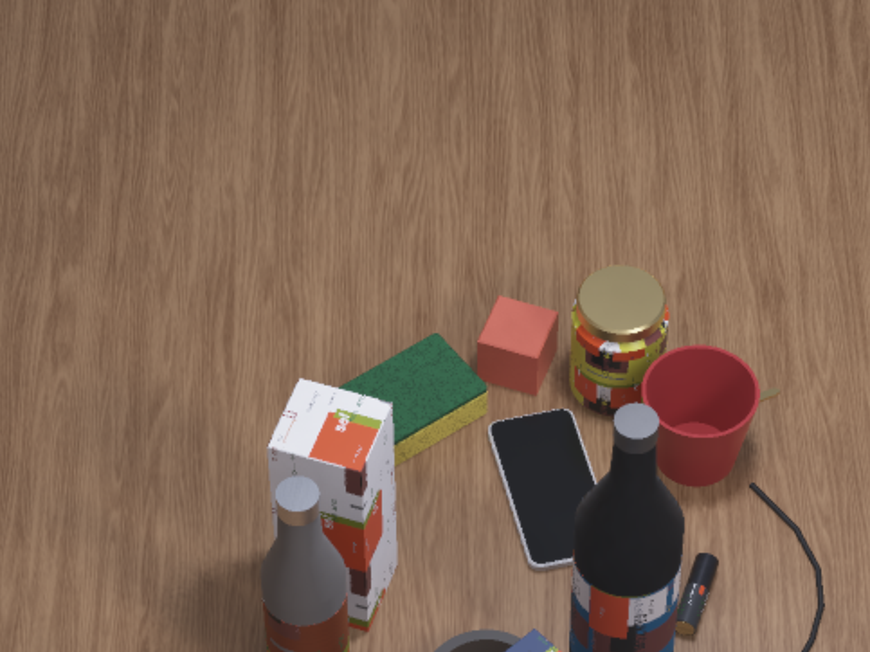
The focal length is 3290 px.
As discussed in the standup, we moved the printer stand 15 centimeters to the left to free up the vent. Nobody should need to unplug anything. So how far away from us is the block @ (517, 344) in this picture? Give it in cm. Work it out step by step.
Physical size ~ 6.0 cm
Opposite edges: (481, 335), (554, 356)
Size in the image = sqrt((554 - 481)**2 + (356 - 335)**2) = 76 px
Distance = focal length * physical size / size in the image = 3290 * 6.0 / 76 = 259.7 cm
